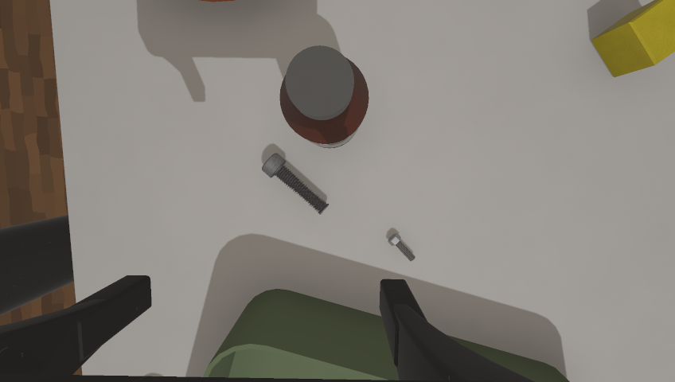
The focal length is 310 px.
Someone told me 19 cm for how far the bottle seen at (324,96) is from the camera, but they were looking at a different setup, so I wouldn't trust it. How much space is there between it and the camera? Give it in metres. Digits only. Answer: 0.137
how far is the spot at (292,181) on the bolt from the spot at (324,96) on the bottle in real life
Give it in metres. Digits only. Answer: 0.121
